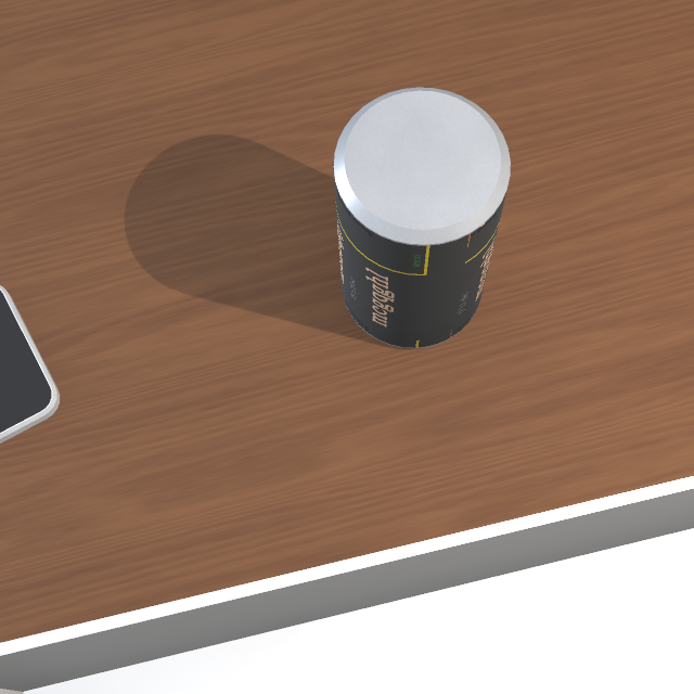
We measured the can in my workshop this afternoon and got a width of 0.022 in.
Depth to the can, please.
16 in
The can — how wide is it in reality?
About 2.4 in, going by the photo. Is 0.022 in a typo?
